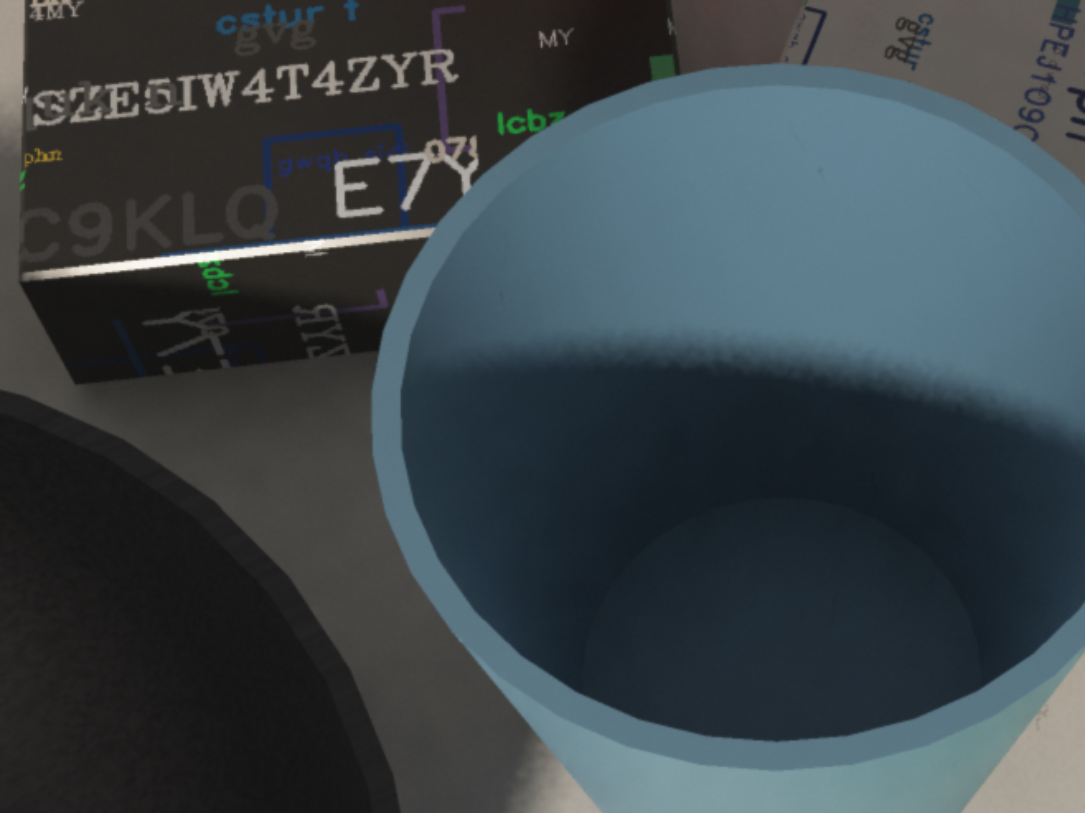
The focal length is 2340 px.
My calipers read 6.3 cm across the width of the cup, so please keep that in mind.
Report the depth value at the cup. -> About 23.7 cm.
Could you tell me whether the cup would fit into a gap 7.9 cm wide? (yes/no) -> Yes.
